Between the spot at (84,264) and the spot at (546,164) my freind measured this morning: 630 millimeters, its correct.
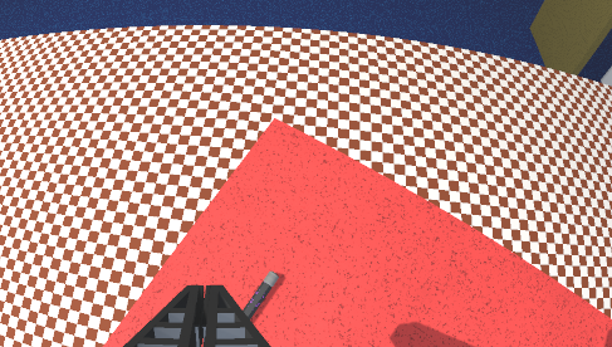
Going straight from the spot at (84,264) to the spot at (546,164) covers 630 millimeters.
